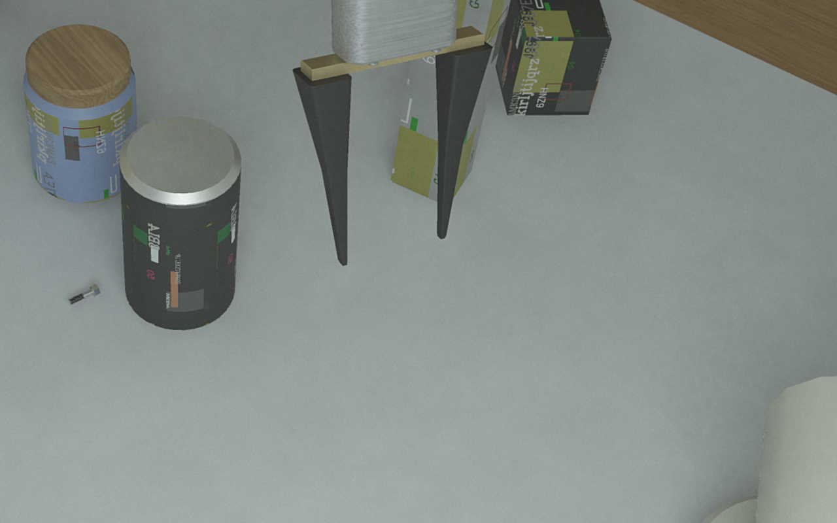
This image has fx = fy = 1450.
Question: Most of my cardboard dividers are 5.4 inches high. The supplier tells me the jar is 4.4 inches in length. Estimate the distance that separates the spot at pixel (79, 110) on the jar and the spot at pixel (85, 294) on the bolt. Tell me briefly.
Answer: I get 4.3 inches.

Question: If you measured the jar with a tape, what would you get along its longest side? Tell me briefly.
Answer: 4.4 inches end to end.

